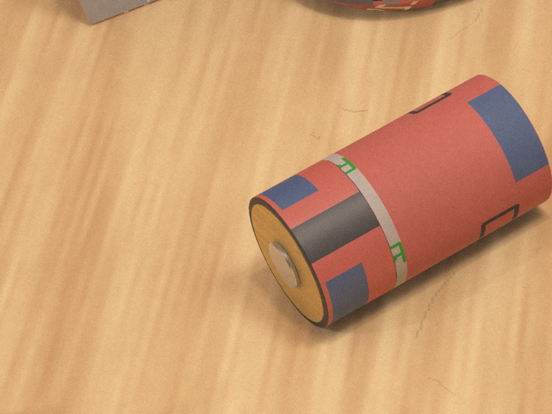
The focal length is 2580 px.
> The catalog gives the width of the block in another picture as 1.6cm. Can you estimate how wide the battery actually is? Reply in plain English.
Just about 3.3cm.
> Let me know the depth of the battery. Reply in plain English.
Roughly 56.4cm from the viewpoint.
